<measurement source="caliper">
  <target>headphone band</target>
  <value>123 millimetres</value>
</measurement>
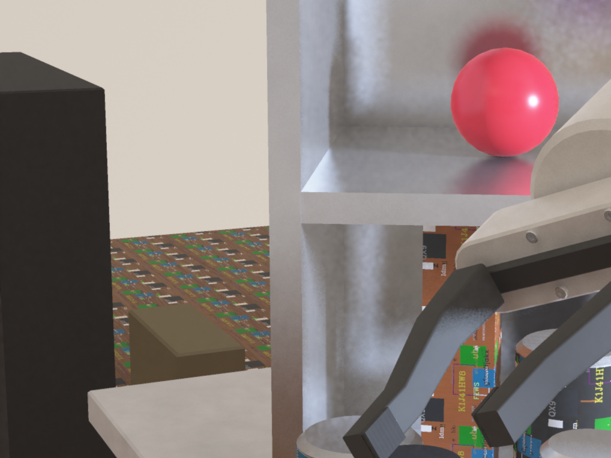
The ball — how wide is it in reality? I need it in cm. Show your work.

Depth ≈ 87.9 cm
Endpoints: (451, 102), (558, 102)
Size in the image = 558 − 451 = 107 px
Focal length ≈ 1450 px
Real size = depth × size in the image / focal length = 87.9 × 107 / 1450 = 6.5 cm
